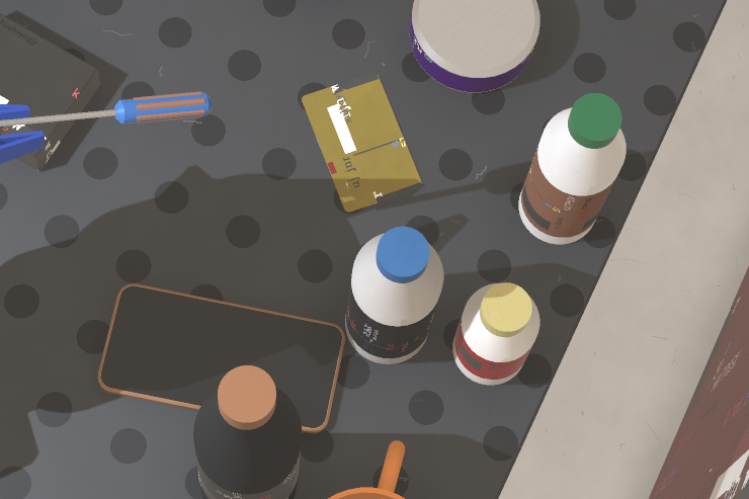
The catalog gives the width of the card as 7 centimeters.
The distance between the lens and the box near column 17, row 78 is 178 centimeters.
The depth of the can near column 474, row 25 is 182 centimeters.
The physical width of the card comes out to 7 centimeters.
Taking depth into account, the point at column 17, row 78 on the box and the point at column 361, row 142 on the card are 30 centimeters apart.
